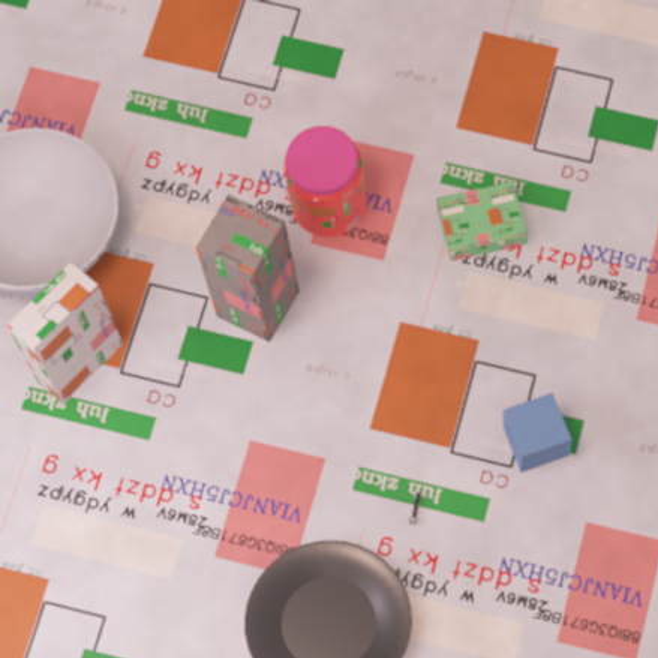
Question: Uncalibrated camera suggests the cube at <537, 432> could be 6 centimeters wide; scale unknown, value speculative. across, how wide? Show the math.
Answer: Distance: about 237.9 cm
Endpoints: (510, 442), (563, 422)
Size in pixels = sqrt((563 - 510)^2 + (442 - 422)^2) = 57 px
Focal length: about 2220 px
Physical size = distance * size in pixels / focal length = 237.9 * 57 / 2220 = 6.1 cm
